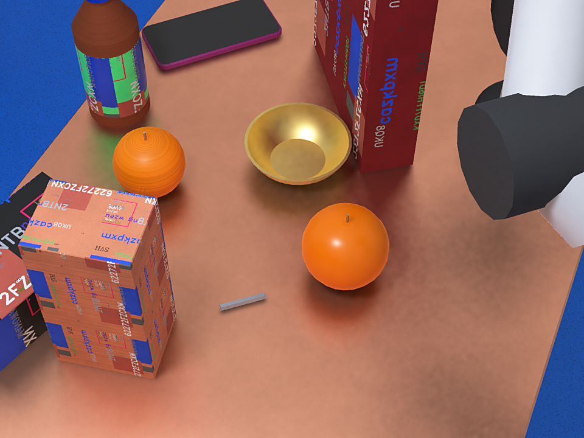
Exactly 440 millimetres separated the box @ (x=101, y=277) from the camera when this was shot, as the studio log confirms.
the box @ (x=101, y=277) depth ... 440 millimetres
